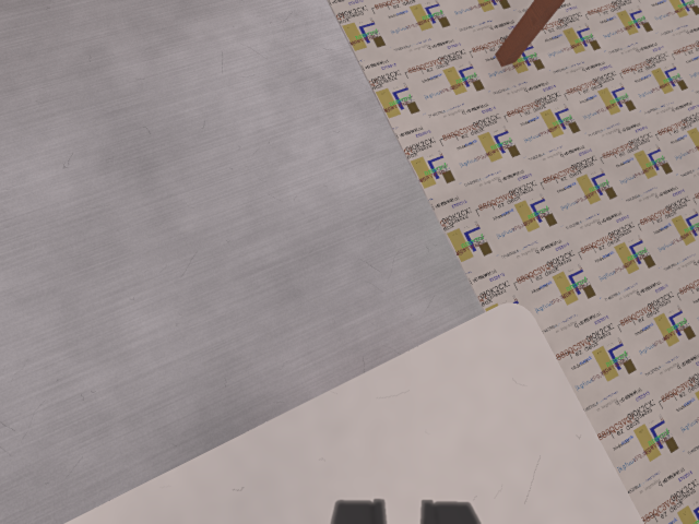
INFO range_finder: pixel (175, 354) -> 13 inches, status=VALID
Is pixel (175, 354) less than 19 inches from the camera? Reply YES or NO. YES
